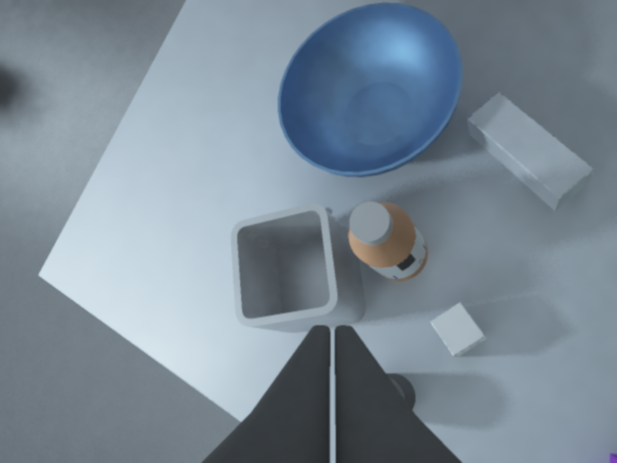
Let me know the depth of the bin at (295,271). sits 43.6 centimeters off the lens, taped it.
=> 43.6 centimeters, going by the figure you gave.
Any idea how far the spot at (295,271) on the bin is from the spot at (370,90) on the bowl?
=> It comes to 18.2 centimeters.
